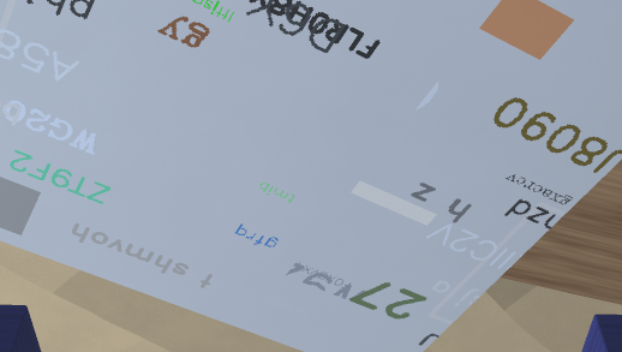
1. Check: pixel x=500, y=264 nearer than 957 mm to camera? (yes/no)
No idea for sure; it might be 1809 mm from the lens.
yes
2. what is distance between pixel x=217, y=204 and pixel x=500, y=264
103 mm
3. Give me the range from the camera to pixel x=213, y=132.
266 mm
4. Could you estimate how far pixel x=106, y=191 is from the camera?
284 mm
